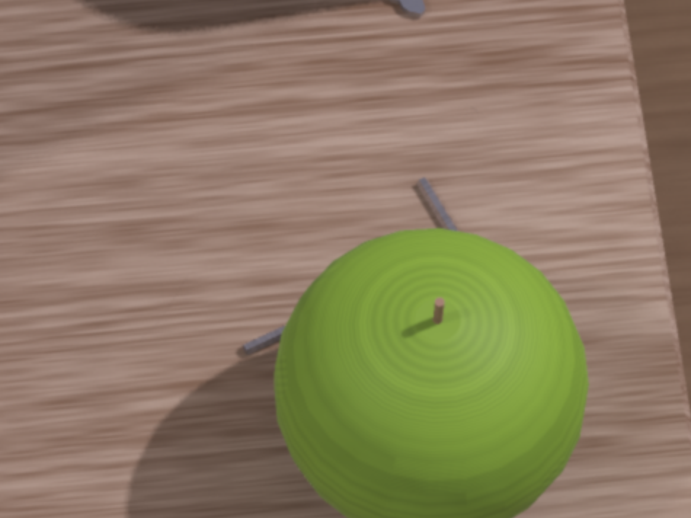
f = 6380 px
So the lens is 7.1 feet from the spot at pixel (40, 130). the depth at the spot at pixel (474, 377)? 6.6 feet
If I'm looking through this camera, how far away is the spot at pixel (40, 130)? 7.1 feet
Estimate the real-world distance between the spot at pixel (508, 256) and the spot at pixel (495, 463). 0.2 feet
